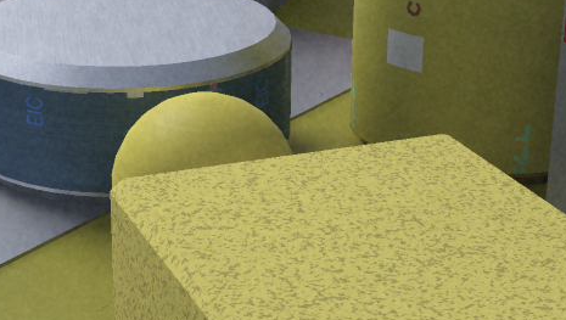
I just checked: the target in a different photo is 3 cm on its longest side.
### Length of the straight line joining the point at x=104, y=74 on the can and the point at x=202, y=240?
10.7 cm

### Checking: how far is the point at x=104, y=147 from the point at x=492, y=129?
9.5 cm

